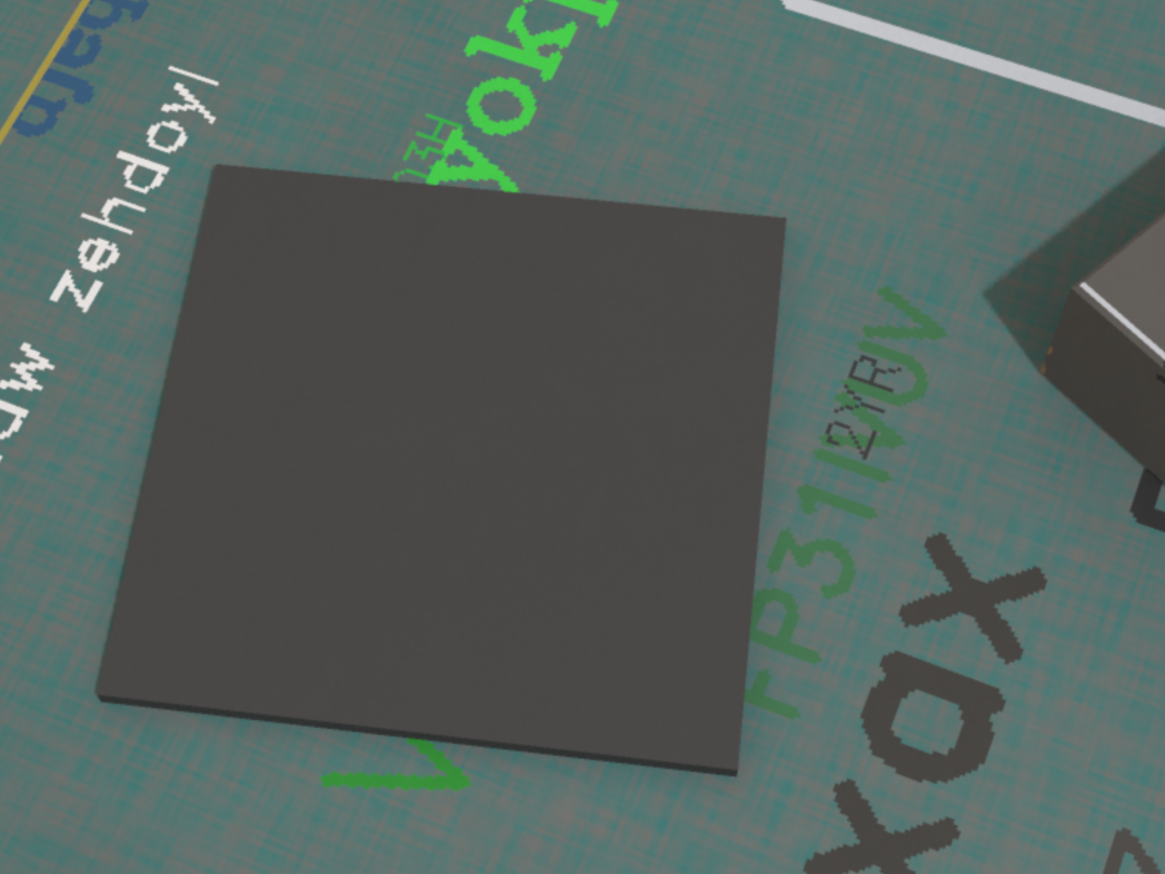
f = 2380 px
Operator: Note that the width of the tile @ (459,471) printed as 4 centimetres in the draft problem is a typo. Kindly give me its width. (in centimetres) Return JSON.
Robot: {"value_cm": 9}
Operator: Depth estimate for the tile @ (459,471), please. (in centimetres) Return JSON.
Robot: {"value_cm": 37}
